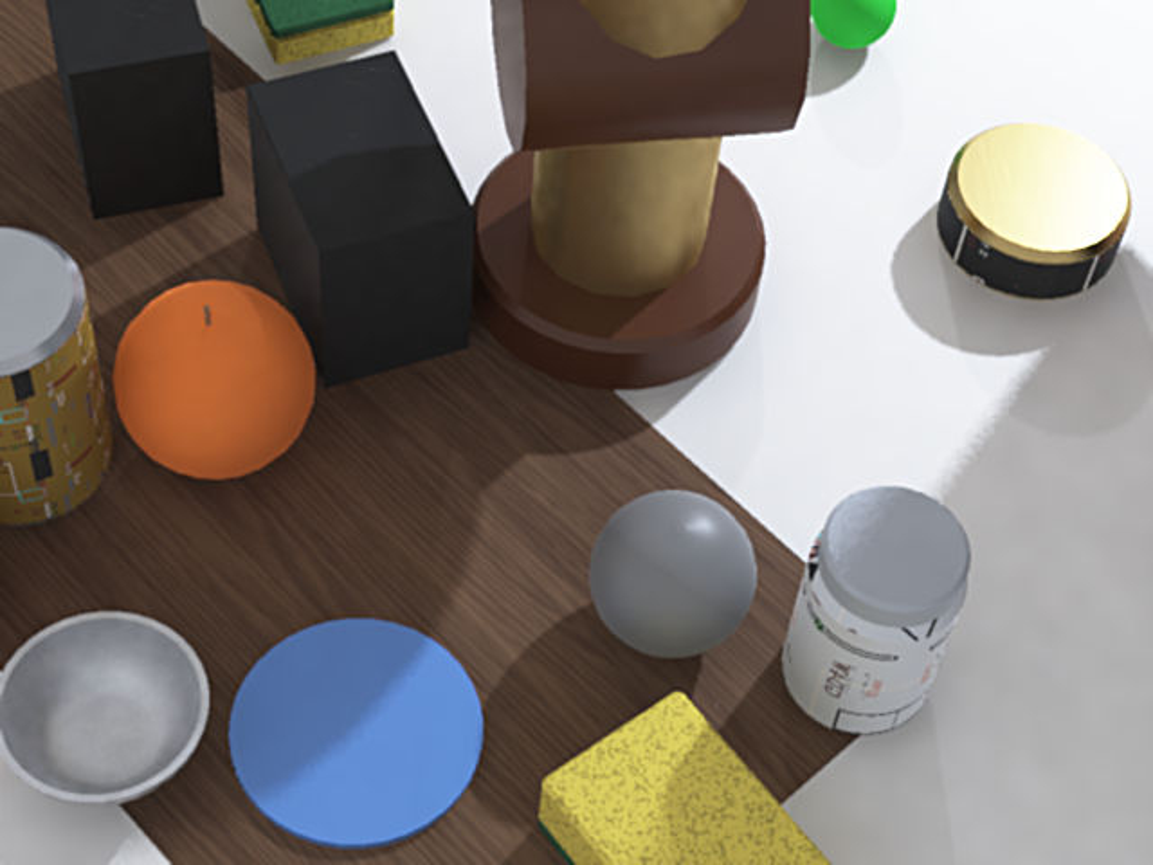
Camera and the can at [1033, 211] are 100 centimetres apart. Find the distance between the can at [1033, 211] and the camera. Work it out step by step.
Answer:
Depth ≈ 100.0 cm (your figure)
There's nothing to calculate: the depth is 100.0 cm.
